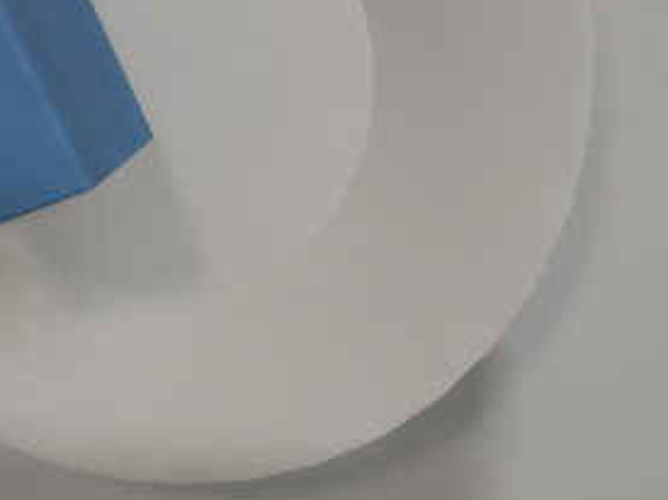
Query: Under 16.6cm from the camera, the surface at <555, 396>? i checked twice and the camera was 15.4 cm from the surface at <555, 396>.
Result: yes
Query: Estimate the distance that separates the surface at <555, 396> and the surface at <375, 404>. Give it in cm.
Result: 3.4cm
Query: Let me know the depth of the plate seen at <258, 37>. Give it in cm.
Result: 13.3cm
